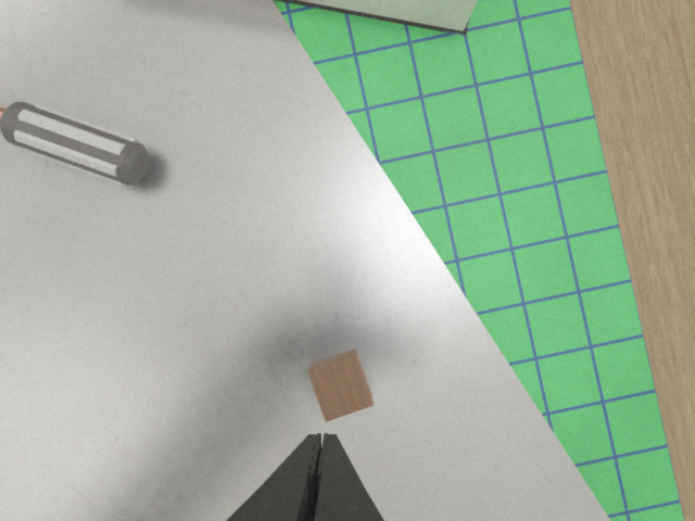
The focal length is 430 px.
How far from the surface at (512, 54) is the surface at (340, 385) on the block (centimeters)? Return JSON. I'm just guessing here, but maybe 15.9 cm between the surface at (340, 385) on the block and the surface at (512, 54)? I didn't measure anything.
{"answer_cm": 17.4}
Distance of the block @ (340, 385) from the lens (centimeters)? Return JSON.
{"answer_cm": 18.9}
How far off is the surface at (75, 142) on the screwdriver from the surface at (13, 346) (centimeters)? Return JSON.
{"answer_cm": 10.2}
